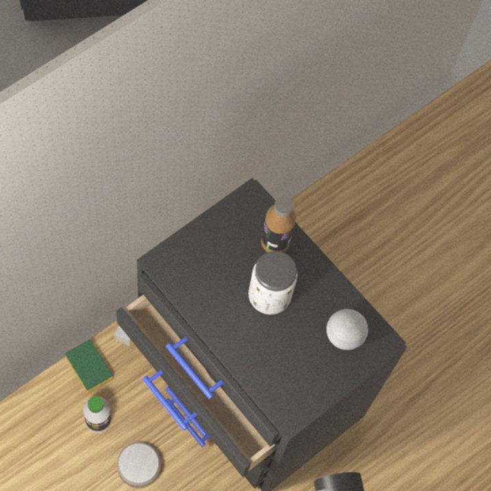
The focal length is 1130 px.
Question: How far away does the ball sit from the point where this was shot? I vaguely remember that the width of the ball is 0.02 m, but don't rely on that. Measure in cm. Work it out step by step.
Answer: Physical size ~ 6.5 cm
Endpoints: (326, 329), (367, 329)
Size in pixels = 367 - 326 = 41 px
Distance from the camera = focal length * physical size / size in pixels = 1130 * 6.5 / 41 = 179.1 cm
